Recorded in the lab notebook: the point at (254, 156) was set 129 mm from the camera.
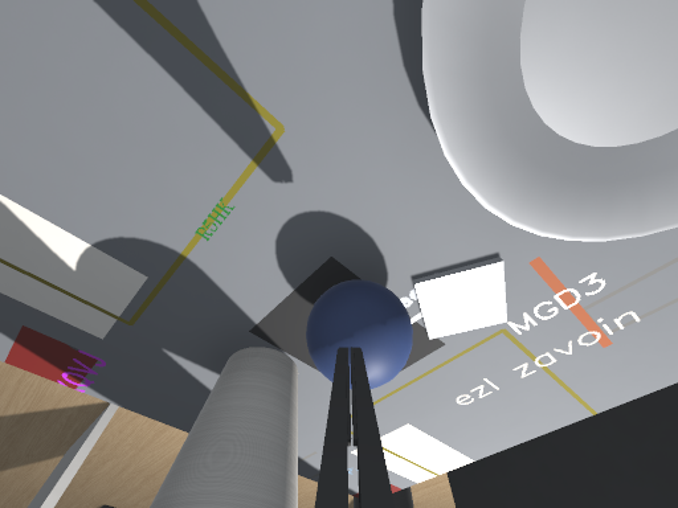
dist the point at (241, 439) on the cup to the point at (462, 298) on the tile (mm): 136
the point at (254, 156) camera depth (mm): 129
